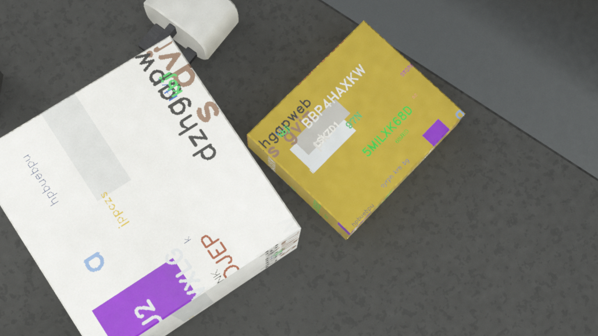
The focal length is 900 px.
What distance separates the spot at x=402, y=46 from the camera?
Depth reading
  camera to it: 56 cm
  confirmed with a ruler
The range from the camera to the spot at x=402, y=46 is 56 cm.
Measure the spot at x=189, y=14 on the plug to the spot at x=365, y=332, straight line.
A string stretched from the spot at x=189, y=14 on the plug to the spot at x=365, y=332 would measure 17.7 cm.
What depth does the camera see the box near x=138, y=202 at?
The camera depth at the box near x=138, y=202 is 38.1 cm.
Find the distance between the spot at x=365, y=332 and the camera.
The spot at x=365, y=332 has a depth from the camera of 43.9 cm.
